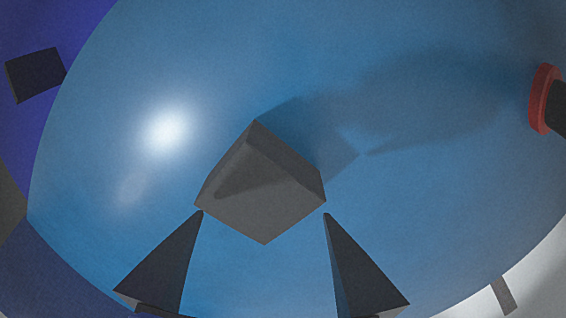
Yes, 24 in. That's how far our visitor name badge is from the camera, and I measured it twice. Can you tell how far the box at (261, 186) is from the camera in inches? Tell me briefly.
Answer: It's about 4.8 in away.
